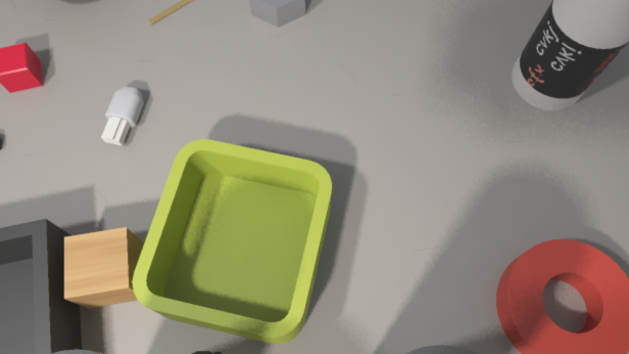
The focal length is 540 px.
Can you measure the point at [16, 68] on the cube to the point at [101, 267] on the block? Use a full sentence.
The segment joining the point at [16, 68] on the cube and the point at [101, 267] on the block has a length of 15.3 cm.
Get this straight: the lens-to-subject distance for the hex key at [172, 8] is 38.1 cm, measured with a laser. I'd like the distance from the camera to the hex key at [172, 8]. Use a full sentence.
The z-distance from the camera to the hex key at [172, 8] is 38.1 cm.
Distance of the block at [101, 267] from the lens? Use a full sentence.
The block at [101, 267] is at a depth of 28 cm.
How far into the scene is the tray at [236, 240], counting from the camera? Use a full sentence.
The distance from the camera to the tray at [236, 240] is 31.6 cm.
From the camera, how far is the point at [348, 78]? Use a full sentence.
Along the camera's viewing axis, the point at [348, 78] is 36.3 cm out.
